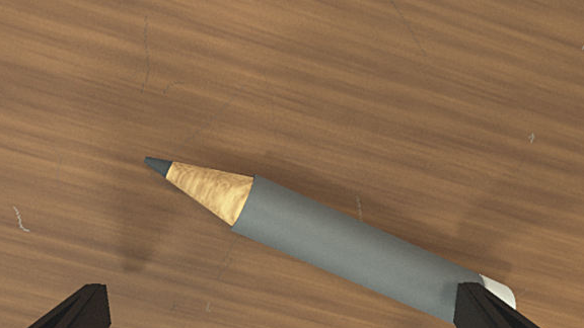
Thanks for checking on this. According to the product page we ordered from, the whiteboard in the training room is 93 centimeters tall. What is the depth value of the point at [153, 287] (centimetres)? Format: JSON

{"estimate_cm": 14.5}

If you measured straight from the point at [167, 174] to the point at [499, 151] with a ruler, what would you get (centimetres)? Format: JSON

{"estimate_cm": 10}

